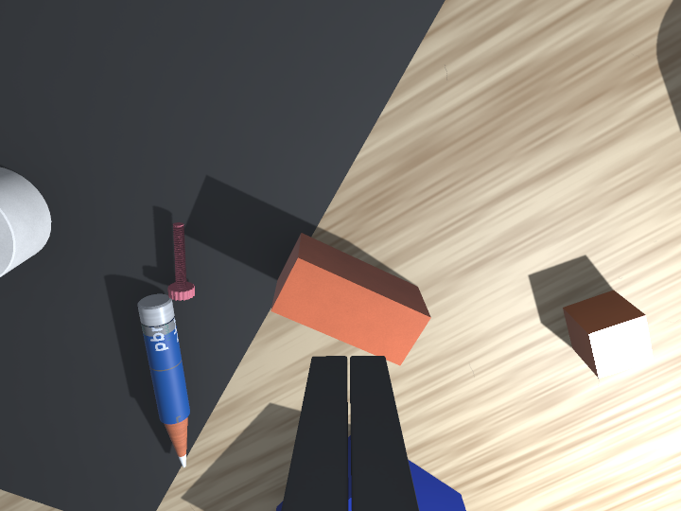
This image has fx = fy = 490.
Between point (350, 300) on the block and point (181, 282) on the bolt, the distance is 9.7 centimeters.
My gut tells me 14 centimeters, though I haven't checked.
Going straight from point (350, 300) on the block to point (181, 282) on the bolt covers 9.7 centimeters.
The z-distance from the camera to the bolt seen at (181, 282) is 27.1 centimeters.
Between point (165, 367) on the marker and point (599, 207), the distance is 26.2 centimeters.
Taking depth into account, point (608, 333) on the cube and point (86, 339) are 30.1 centimeters apart.
